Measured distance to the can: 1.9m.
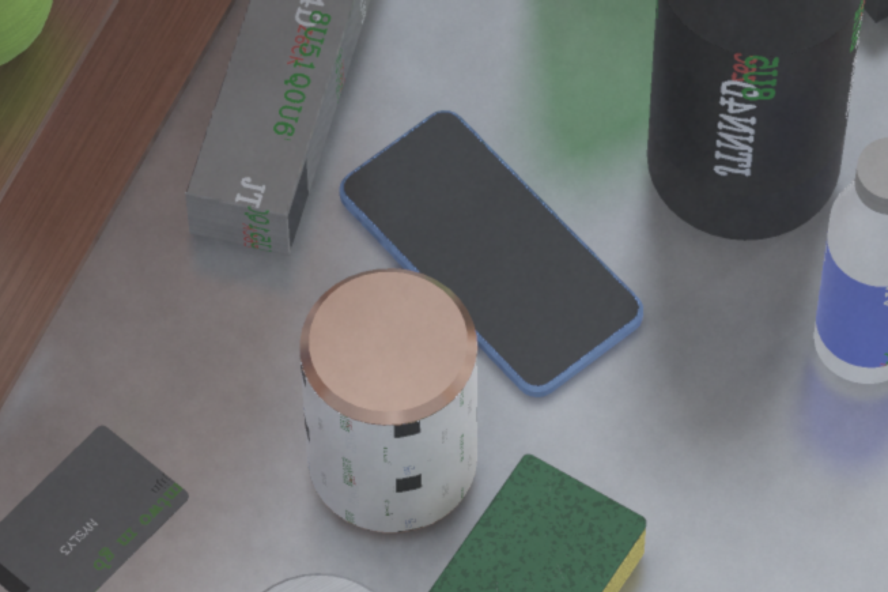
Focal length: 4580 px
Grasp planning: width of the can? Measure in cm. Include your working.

Depth ≈ 190.0 cm (from the question)
Edges: (303, 400), (476, 400)
Apparent span = 476 - 303 = 173 px
Real span = depth · apparent span / focal length = 190.0 · 173 / 4580 = 7.2 cm
